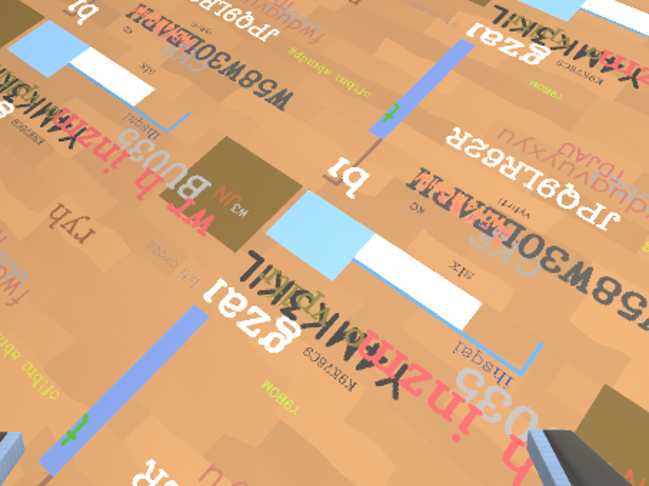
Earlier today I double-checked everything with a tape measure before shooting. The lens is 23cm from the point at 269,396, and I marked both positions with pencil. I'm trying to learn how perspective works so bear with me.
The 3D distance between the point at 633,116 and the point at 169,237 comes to 21cm.
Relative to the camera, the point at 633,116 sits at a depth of 29cm.
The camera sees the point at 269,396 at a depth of 23cm.
